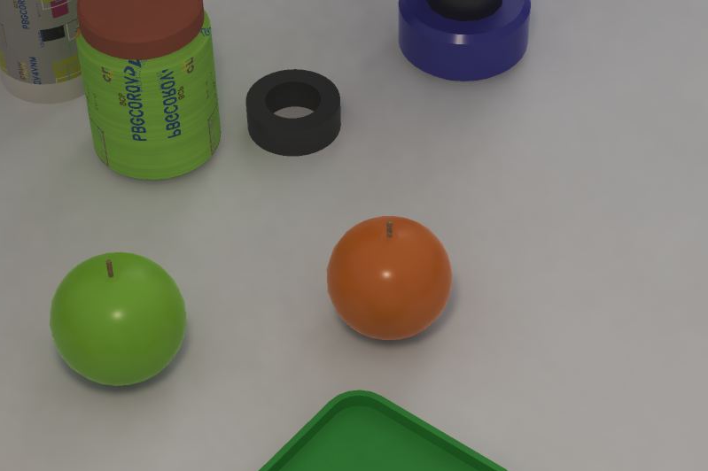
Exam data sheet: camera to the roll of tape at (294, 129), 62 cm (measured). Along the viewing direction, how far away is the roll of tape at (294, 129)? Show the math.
Distance = 62.0 cm (given)
So the depth is 62.0 cm.
